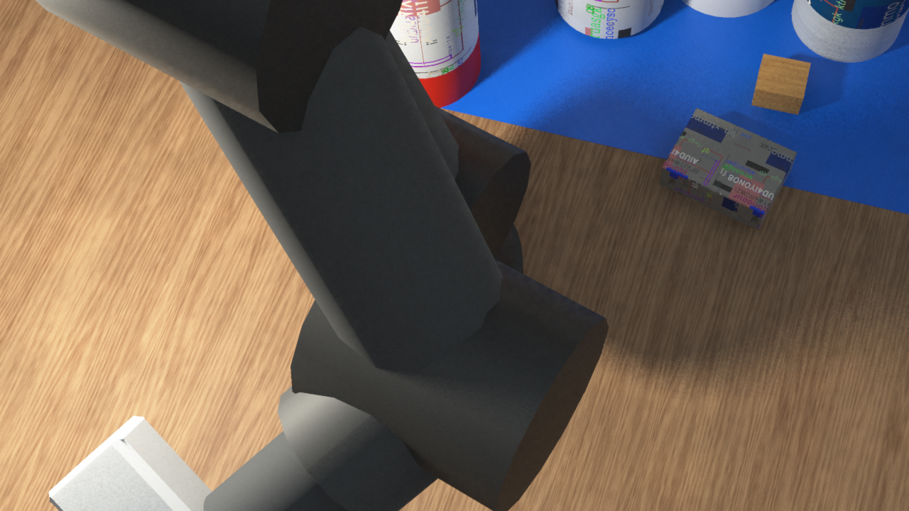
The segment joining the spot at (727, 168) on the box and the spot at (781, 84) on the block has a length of 7.9 cm.
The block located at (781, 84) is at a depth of 89.3 cm.
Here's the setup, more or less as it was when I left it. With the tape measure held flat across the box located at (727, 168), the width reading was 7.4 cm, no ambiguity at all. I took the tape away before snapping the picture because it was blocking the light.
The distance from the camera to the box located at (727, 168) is 86.9 cm.
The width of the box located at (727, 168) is 7.4 cm.
